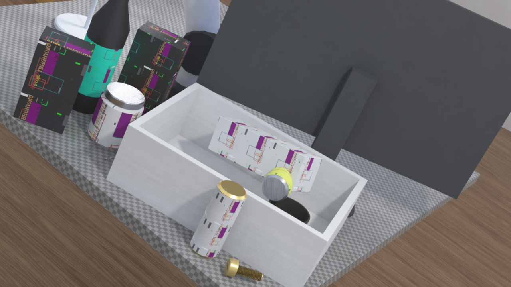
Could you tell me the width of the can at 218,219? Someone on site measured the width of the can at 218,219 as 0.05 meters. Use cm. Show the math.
Physical size = 5.0 cm (given)
So the width is 5.0 cm.
